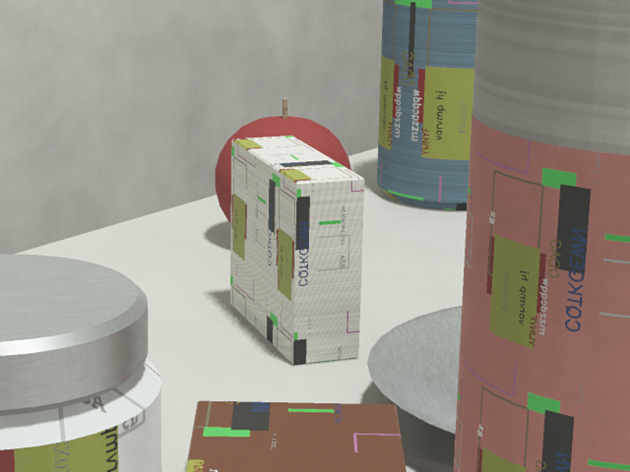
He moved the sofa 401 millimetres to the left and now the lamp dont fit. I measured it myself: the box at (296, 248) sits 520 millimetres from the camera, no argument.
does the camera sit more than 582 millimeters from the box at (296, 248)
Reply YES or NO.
NO
